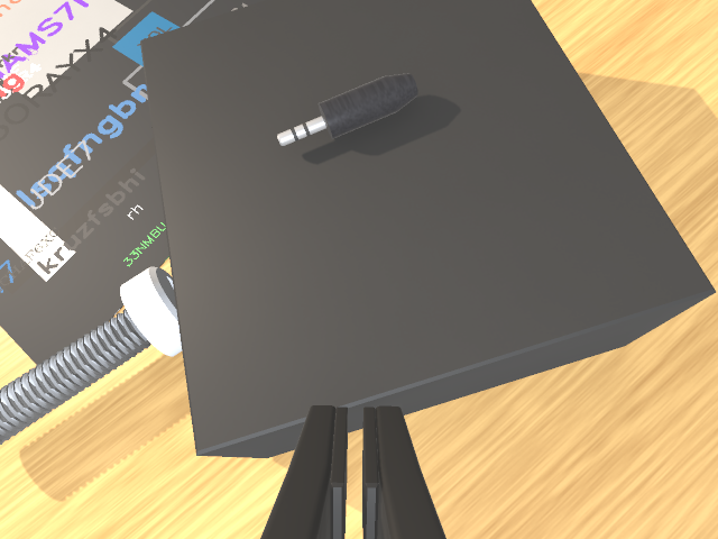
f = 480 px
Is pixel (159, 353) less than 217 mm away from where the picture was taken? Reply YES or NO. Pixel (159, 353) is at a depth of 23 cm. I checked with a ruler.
NO

